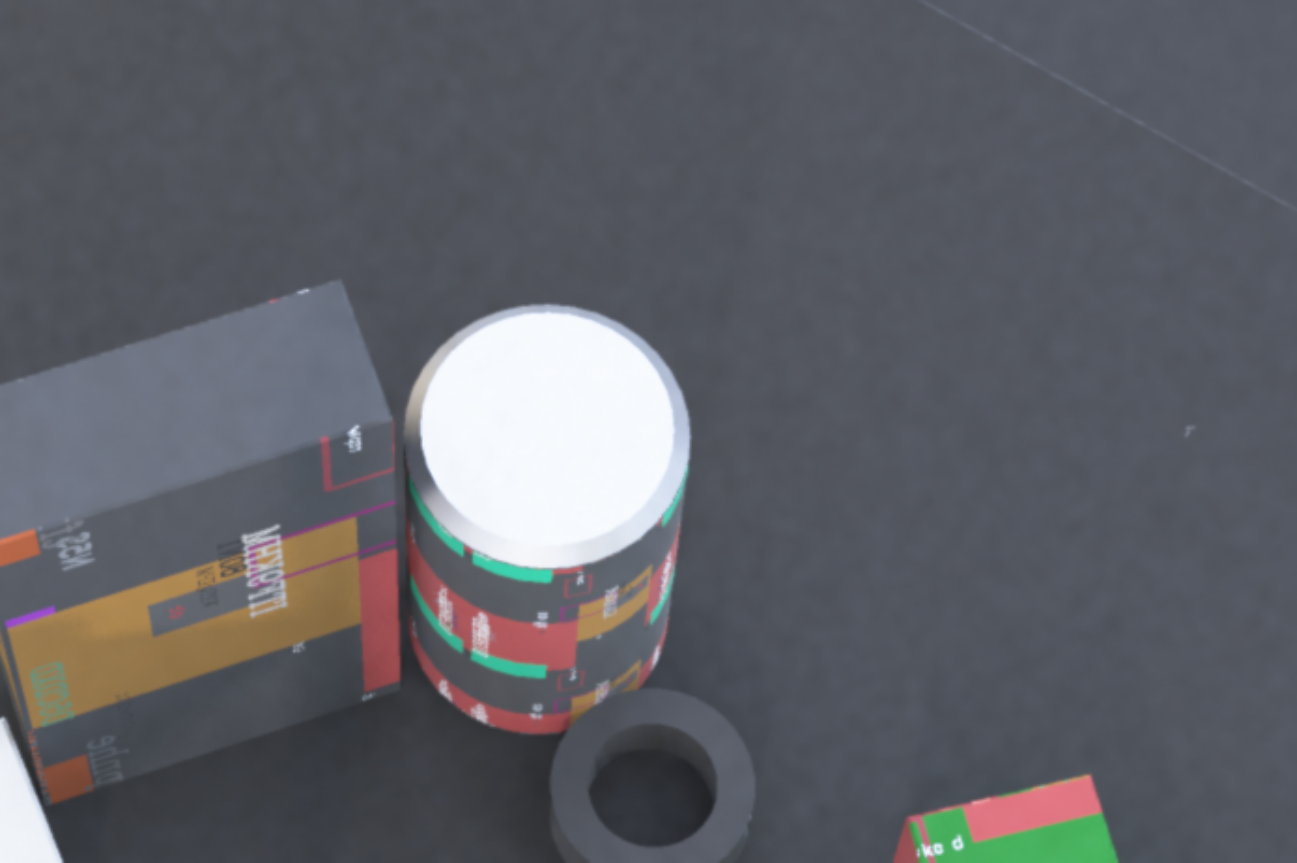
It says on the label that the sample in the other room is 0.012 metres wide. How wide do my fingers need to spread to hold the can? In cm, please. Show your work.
Depth ≈ 100.7 cm
Edges: (406, 519), (679, 519)
Apparent size = 679 − 406 = 273 px
Focal length ≈ 4350 px
True size = depth × apparent size ÷ focal length = 100.7 × 273 ÷ 4350 = 6.3 cm
